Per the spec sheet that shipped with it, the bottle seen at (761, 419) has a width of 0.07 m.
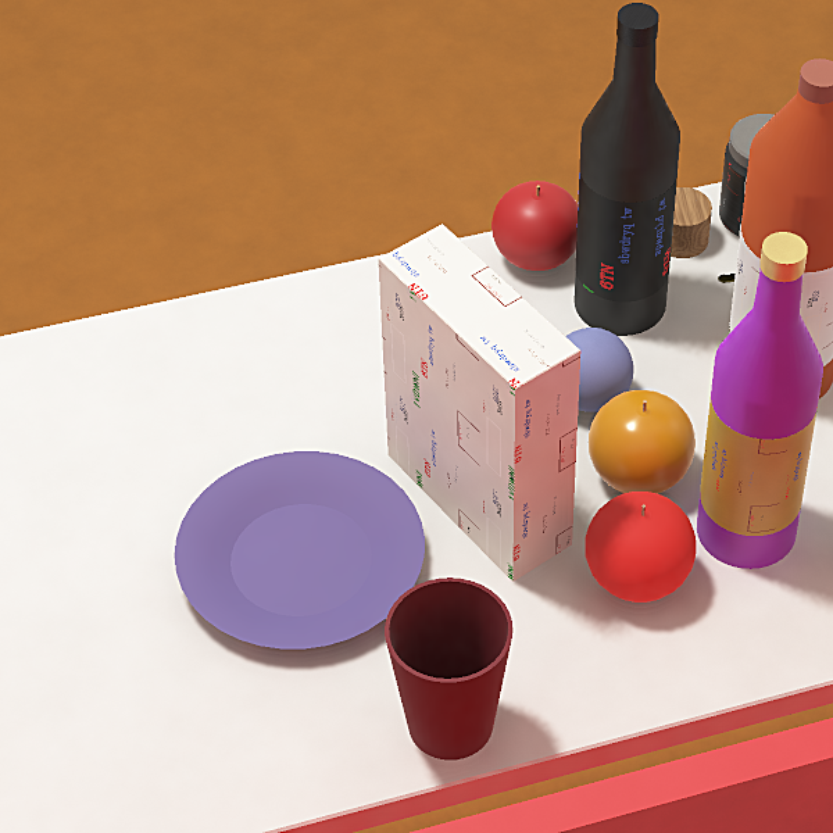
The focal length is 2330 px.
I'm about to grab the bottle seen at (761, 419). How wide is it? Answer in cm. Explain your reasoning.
Actual span = 7.0 cm (as stated)
So the width is 7.0 cm.
